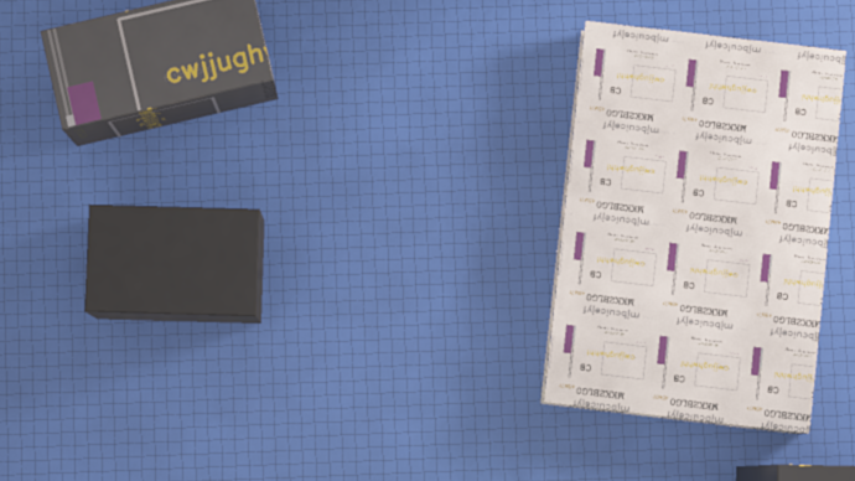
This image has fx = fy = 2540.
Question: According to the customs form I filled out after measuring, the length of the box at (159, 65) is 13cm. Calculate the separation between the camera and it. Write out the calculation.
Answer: Actual size = 13.0 cm, as given
Opposite edges: (54, 89), (264, 40)
Apparent size = √((264 - 54)² + (89 - 40)²) = 216 px
Distance from the camera = focal length × actual size / apparent size = 2540 × 13.0 / 216 = 152.9 cm
